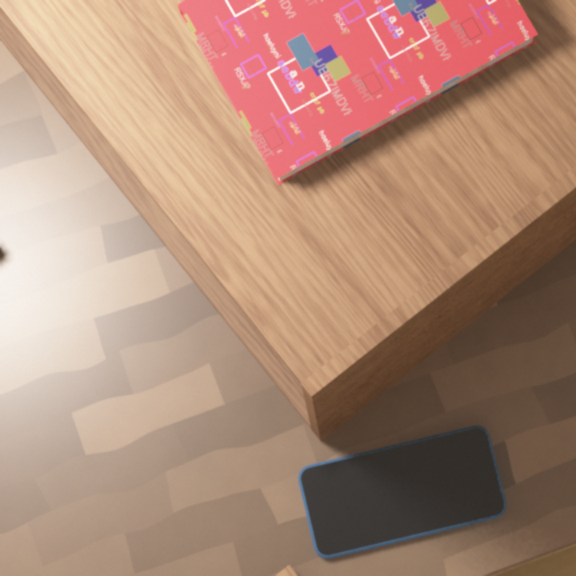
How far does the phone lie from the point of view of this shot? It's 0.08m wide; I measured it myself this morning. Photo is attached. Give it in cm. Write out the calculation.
True size: about 8.0 cm (your figure)
Edge pixels: (391, 446), (413, 538)
Apparent size = sqrt((413 - 391)^2 + (538 - 446)^2) = 95 px
Focal length: about 2820 px
Distance = focal length * true size / apparent size = 2820 * 8.0 / 95 = 237.5 cm
